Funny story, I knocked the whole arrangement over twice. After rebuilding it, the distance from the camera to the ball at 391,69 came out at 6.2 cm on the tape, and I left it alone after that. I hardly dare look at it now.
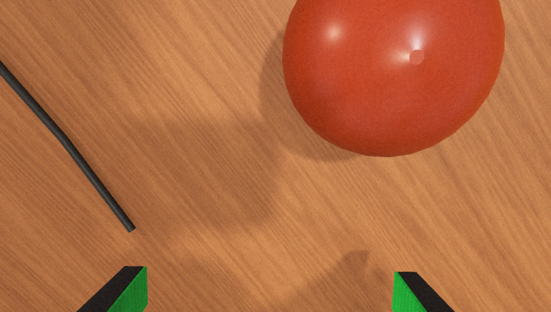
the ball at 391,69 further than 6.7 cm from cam no
